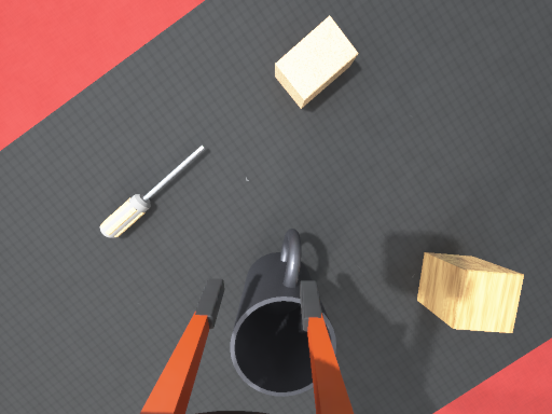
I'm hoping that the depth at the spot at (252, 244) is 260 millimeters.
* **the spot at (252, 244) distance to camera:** 259 millimeters
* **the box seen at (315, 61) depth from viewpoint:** 217 millimeters
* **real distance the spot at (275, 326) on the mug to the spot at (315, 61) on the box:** 255 millimeters
